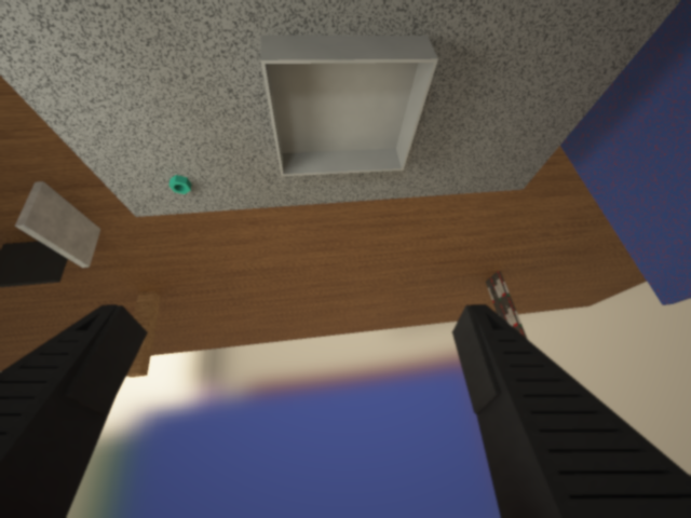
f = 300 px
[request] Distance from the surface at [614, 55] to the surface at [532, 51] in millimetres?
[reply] 113 mm
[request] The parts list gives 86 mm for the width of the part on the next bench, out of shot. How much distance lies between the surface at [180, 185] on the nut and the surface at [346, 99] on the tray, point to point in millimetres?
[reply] 285 mm
